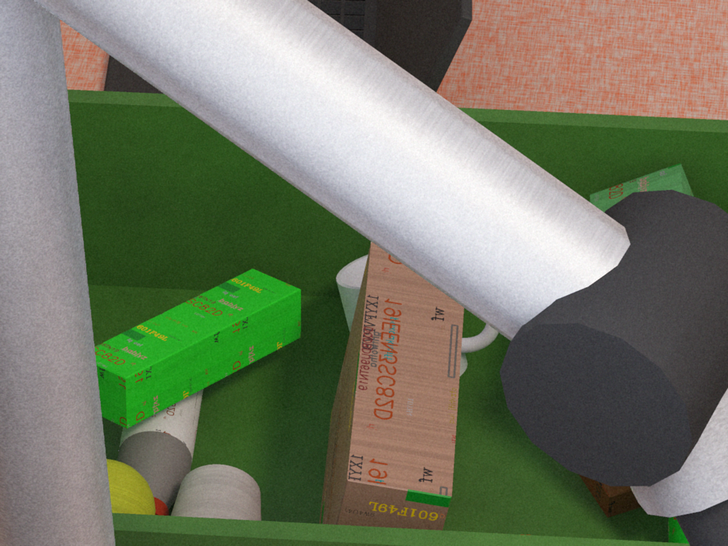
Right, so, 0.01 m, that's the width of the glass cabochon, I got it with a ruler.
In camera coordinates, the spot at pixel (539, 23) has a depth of 2.31 m.
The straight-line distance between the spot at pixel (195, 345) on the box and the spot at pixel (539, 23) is 0.54 m.
